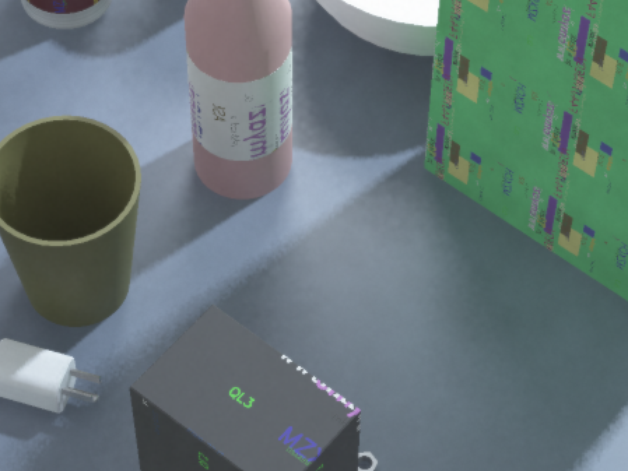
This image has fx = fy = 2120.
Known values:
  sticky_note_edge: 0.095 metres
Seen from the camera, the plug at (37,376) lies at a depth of 1.179 metres.
